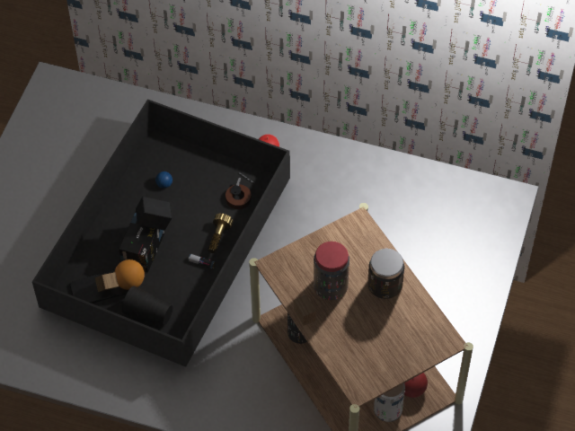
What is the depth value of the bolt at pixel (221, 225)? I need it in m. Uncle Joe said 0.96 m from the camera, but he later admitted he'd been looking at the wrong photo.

Close to 3.94 m.

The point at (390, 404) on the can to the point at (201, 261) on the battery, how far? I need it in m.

0.63 m or so.

